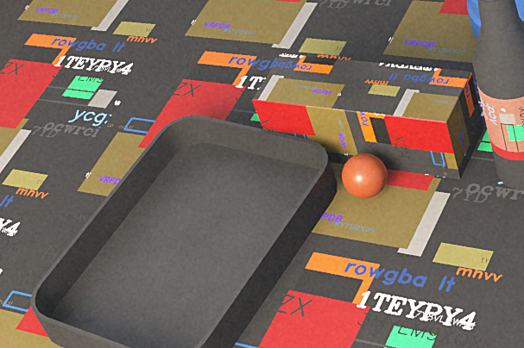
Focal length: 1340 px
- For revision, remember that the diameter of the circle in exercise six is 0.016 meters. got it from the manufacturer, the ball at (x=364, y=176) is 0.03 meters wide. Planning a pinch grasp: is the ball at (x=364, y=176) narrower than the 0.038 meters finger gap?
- Yes.
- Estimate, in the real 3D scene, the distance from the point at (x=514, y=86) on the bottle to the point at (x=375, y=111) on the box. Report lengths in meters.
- 0.109 meters.
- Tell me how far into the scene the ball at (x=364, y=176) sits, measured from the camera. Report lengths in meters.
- 0.9 meters.
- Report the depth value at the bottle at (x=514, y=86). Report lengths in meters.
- 0.821 meters.
